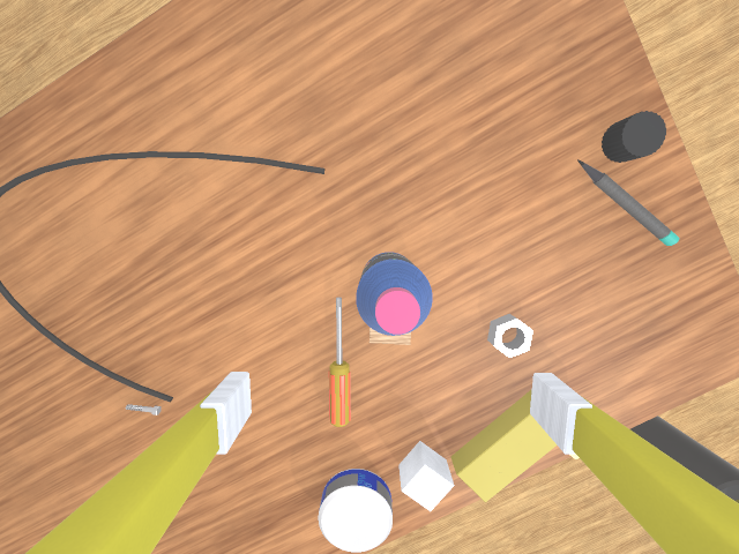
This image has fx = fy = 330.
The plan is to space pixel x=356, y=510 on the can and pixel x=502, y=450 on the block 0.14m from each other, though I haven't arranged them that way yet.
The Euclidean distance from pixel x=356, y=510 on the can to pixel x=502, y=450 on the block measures 0.18m.
